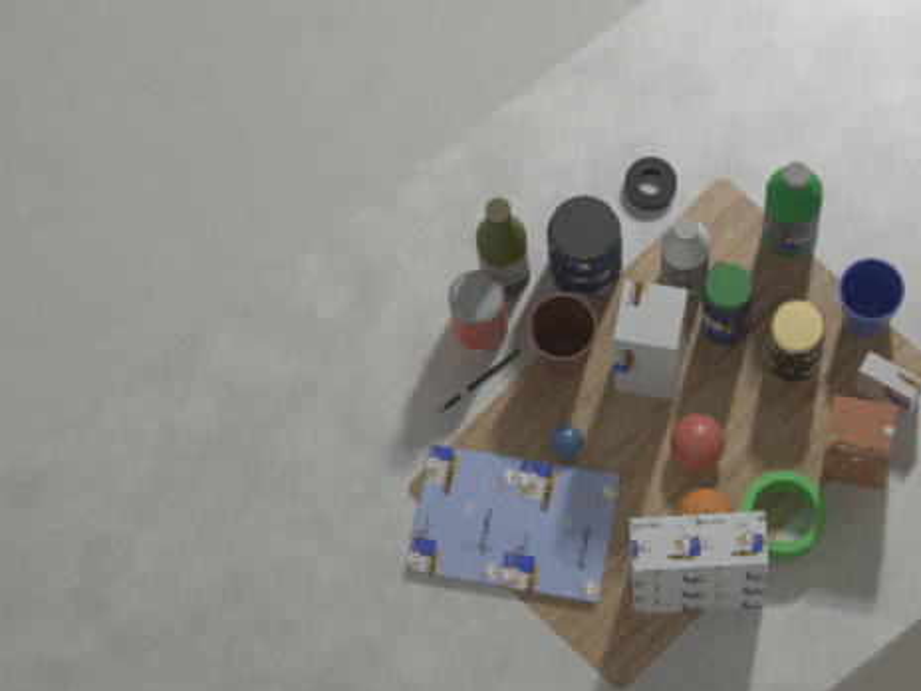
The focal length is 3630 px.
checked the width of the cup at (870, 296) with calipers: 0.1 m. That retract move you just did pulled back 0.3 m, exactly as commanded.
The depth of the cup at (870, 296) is 5.76 m.
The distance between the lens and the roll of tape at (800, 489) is 5.64 m.
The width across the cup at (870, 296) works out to 0.1 m.
